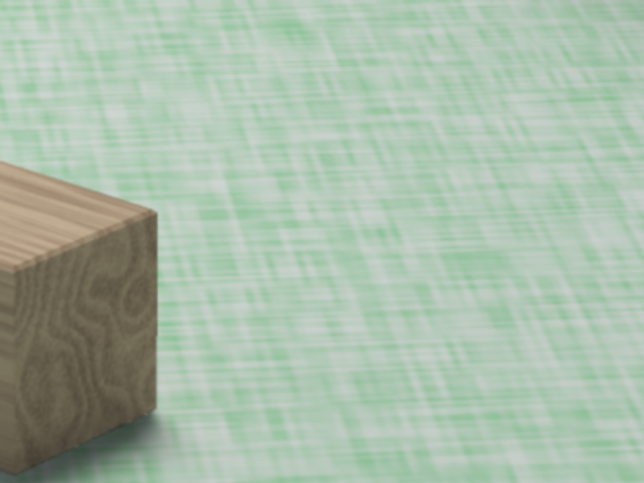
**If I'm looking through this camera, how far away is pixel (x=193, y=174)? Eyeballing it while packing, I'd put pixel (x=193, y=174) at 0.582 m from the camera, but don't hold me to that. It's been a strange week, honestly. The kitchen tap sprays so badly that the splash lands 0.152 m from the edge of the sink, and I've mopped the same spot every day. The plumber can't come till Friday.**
approximately 0.8 m

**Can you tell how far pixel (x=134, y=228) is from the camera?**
approximately 0.684 m

